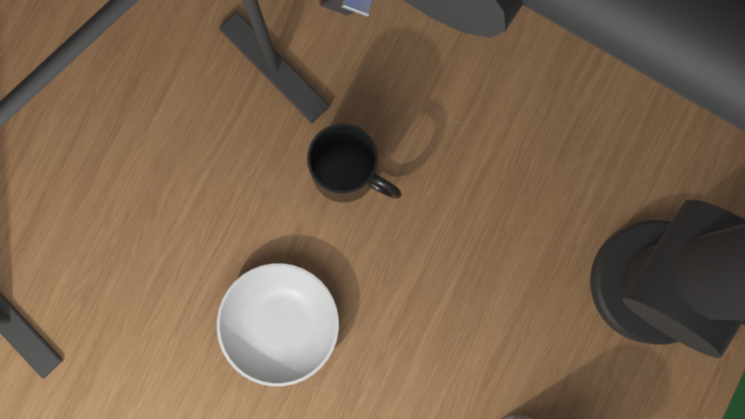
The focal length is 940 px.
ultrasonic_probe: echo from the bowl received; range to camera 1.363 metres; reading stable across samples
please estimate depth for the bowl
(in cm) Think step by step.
Depth ~ 136.3 cm, as given
So the depth is 136.3 cm.
